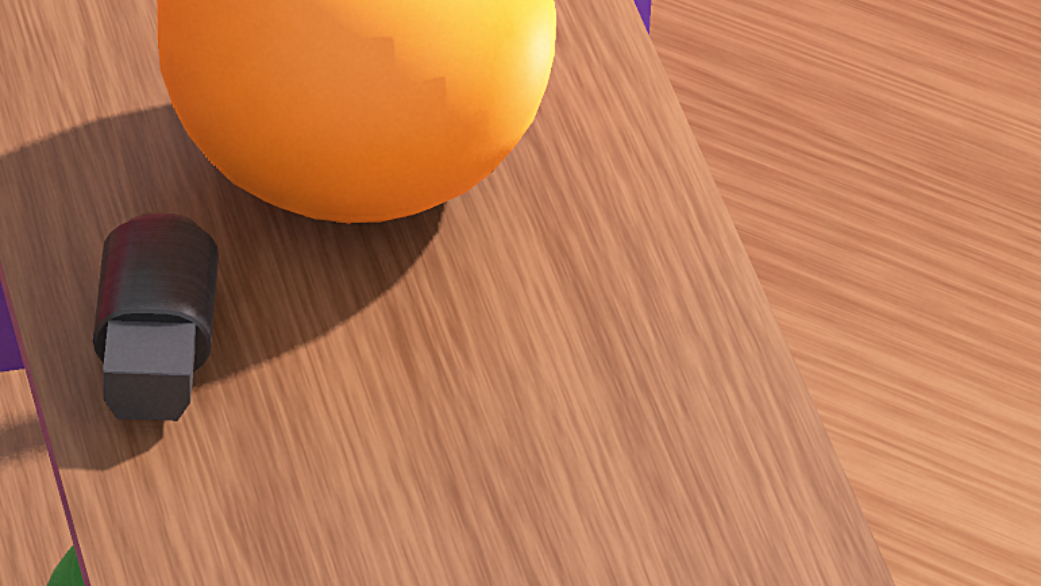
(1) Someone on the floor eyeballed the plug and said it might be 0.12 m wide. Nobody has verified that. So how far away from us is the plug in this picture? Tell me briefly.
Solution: Roughly 1.05 m.
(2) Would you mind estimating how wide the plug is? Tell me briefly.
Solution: About 0.02 m.
